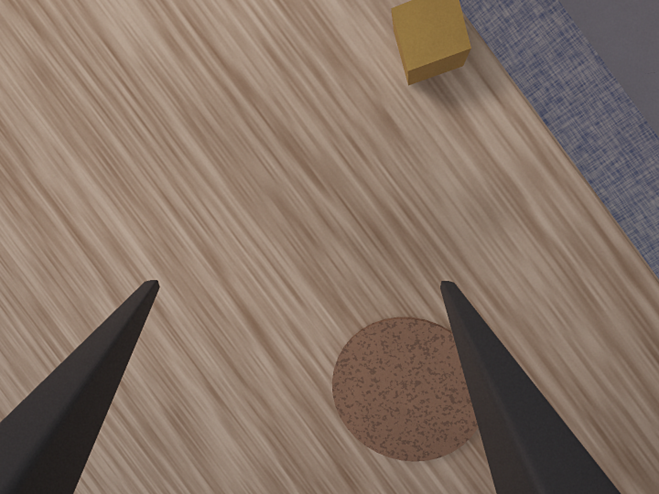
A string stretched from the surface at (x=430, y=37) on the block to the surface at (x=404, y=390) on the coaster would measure 19.7 centimeters.
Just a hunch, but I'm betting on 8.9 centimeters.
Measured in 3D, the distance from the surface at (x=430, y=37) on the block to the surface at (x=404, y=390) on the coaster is 19.7 centimeters.
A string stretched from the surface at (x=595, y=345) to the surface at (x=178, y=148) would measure 27.6 centimeters.
